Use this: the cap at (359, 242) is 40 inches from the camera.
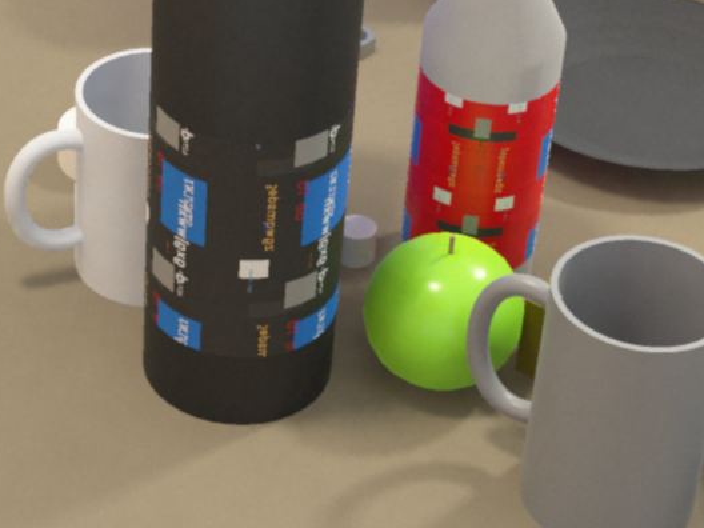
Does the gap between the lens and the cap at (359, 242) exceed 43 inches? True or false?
false
